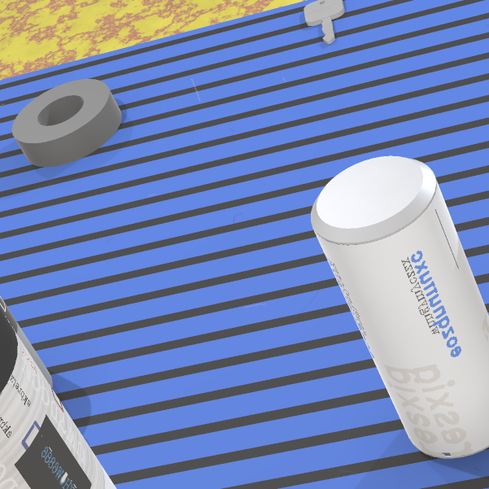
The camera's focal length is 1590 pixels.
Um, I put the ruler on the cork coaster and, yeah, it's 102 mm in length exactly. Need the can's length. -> 139 mm
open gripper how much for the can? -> 52 mm
